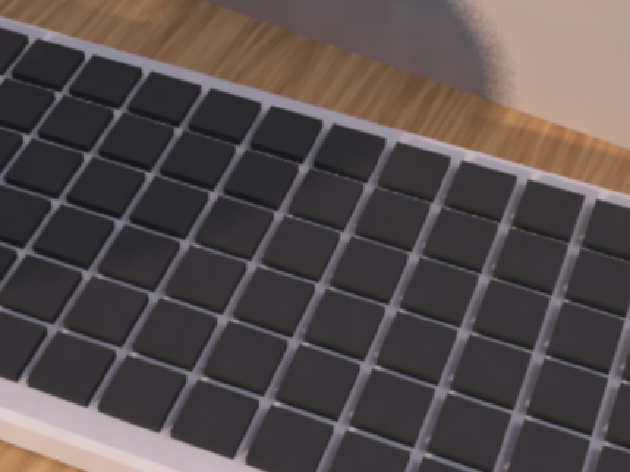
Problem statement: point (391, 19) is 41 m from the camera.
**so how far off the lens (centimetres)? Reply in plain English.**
I think there's been a mix-up: it looks like 41.1 centimetres, not 41 m.

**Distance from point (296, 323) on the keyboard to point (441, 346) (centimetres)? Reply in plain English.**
About 3.6 centimetres.

